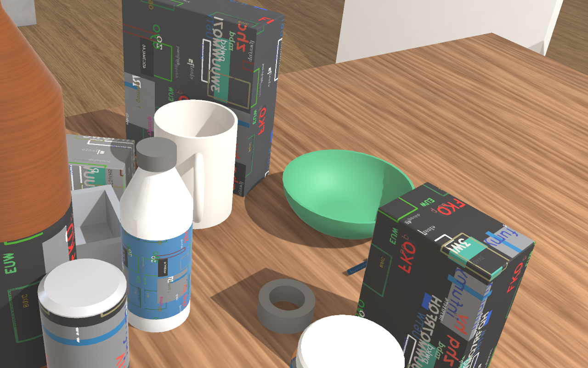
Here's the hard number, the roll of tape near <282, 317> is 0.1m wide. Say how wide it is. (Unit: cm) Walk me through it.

Physical span ≈ 10.0 cm (given)
No estimate is needed, so the answer is 10.0 cm.
